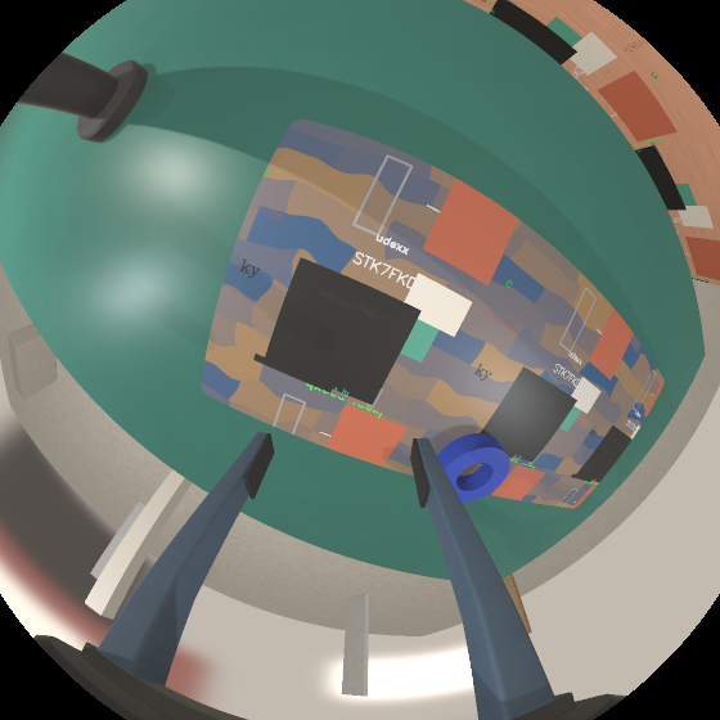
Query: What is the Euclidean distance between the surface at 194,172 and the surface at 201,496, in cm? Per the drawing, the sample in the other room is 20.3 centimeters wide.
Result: Around 211.6 centimeters, point to point.
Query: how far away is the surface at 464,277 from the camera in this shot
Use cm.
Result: It's about 15.3 centimeters away.
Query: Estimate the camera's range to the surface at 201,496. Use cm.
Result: About 155.6 centimeters.
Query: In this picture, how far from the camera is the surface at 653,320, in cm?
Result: 15.2 centimeters from the camera.
